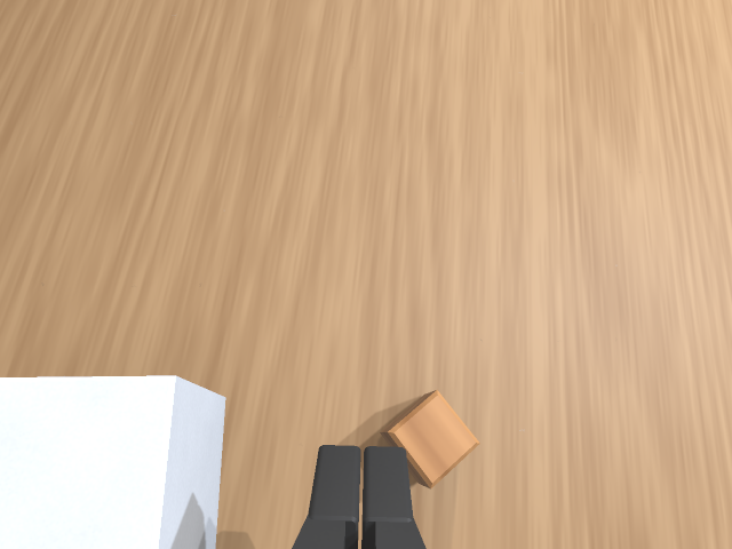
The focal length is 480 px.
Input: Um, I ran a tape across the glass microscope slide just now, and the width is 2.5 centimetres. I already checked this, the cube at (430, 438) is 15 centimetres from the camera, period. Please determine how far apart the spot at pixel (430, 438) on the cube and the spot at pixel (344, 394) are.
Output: About 3.7 centimetres.
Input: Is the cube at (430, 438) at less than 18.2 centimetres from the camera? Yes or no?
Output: Yes.
